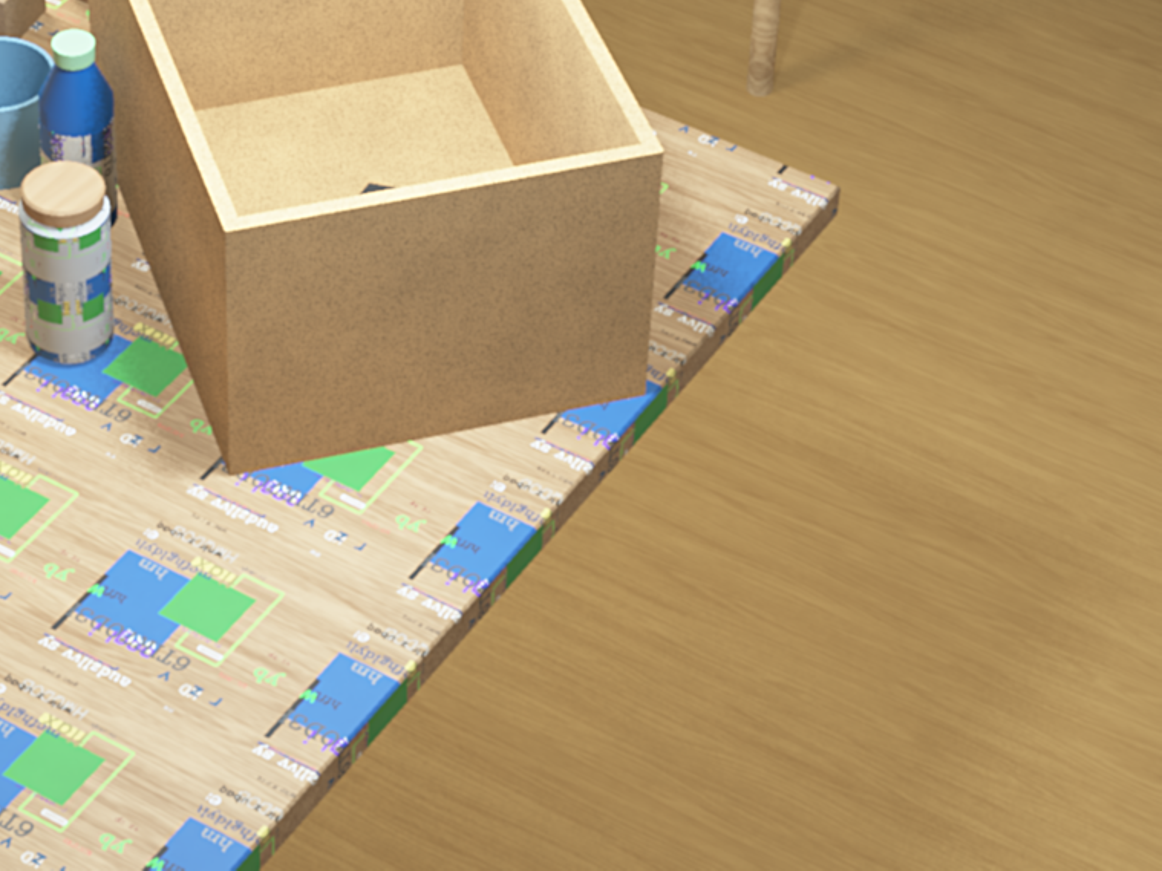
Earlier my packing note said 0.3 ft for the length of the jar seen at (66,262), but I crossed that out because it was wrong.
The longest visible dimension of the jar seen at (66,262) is 0.5 ft.
